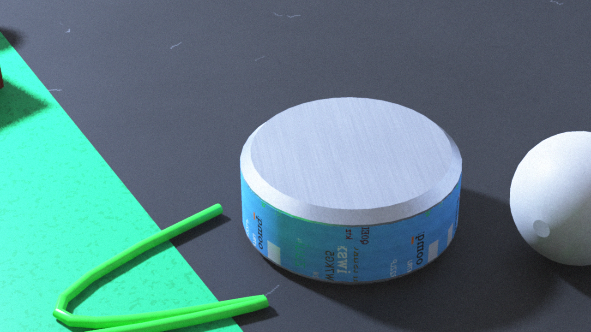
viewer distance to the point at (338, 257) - 434 millimeters
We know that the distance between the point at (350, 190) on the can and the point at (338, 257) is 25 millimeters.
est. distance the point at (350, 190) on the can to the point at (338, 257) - 25 millimeters
